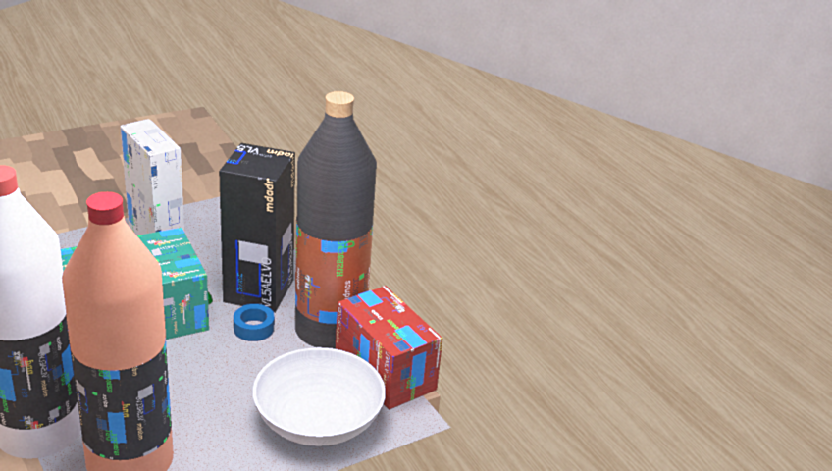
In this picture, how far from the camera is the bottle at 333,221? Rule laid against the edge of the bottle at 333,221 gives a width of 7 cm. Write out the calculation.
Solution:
Actual size = 7.0 cm, as given
Endpoints: (296, 219), (371, 221)
Apparent size = √((371 - 296)² + (221 - 219)²) = 75 px
Focal length ≈ 1060 px
Depth = focal length · actual size / apparent size = 1060 · 7.0 / 75 = 98.9 cm
